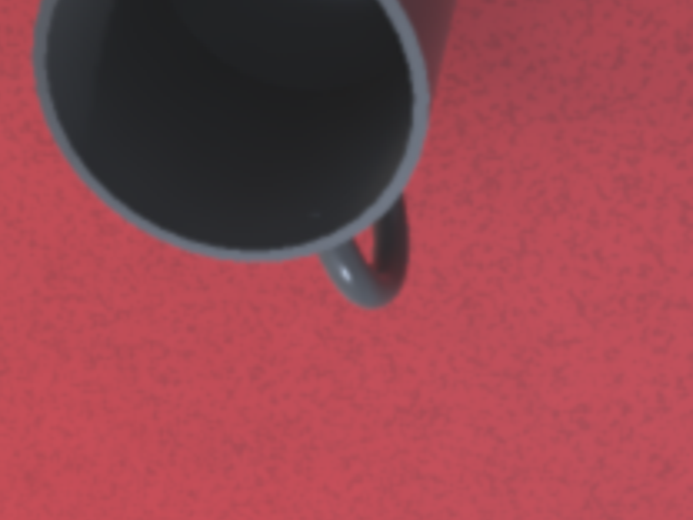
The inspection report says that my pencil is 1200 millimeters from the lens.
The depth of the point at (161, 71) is 311 millimeters.
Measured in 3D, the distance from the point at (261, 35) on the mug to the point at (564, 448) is 172 millimeters.
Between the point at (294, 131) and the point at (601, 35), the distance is 84 millimeters.
